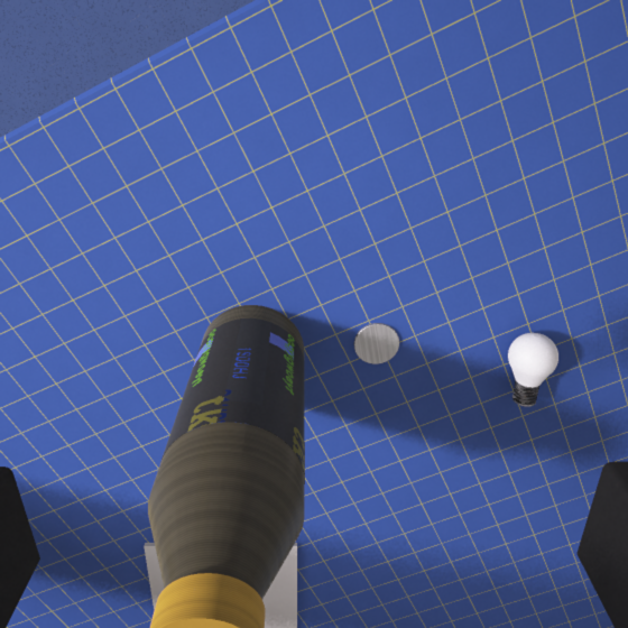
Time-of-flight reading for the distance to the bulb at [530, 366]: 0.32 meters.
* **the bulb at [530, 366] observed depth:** 0.32 meters
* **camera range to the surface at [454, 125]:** 0.29 meters
